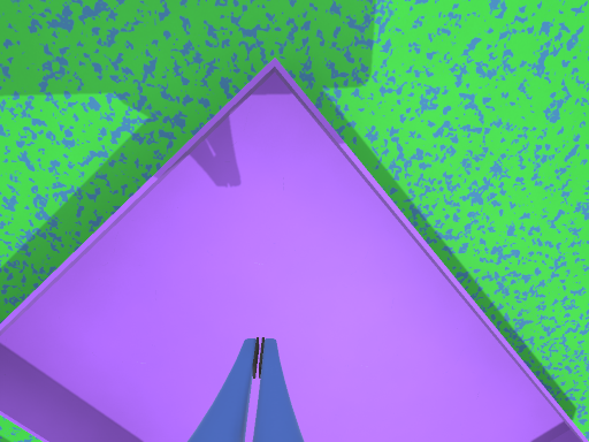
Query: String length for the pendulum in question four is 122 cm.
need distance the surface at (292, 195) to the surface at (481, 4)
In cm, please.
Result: 12
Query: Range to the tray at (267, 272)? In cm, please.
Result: 18
